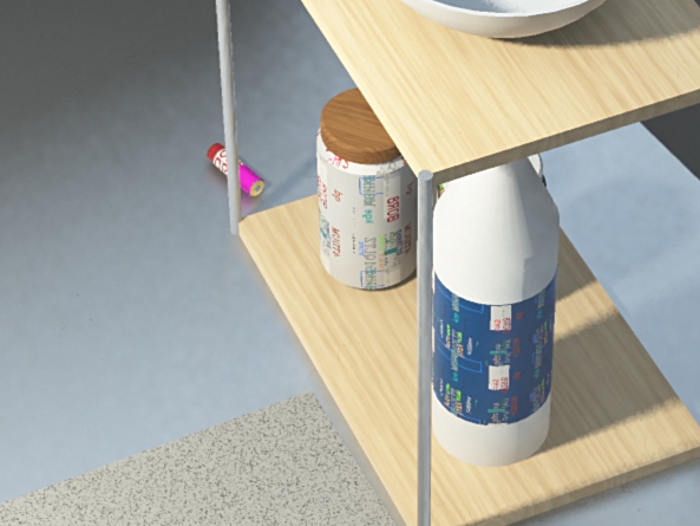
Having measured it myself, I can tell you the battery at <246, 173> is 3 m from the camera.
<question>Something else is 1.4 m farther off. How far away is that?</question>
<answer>4.4 m.</answer>
